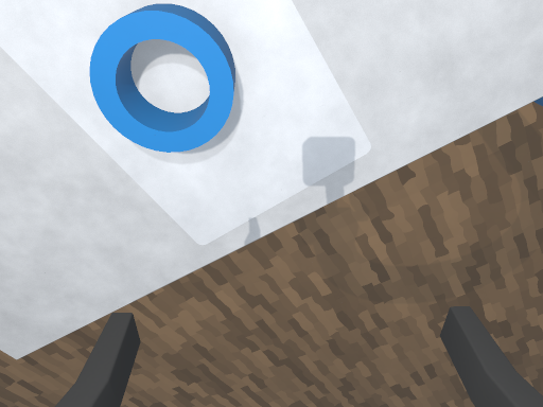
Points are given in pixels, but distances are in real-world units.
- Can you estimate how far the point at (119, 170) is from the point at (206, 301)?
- Around 1.355 m
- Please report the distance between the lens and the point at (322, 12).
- Around 0.335 m
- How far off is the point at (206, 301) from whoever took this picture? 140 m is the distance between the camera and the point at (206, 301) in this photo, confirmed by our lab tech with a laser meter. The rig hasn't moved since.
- That 140 m doesn't fit this picture. I'd estimate 1.677 m.
